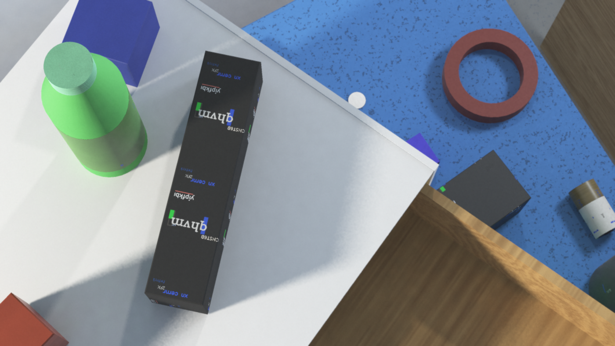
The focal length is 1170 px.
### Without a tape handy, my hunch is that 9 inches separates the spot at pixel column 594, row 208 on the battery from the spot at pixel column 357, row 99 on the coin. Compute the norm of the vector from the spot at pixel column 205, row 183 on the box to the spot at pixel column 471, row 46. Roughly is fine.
25 inches.

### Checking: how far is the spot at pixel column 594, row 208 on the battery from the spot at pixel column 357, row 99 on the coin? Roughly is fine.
12 inches.

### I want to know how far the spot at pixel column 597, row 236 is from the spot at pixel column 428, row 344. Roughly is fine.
18 inches.

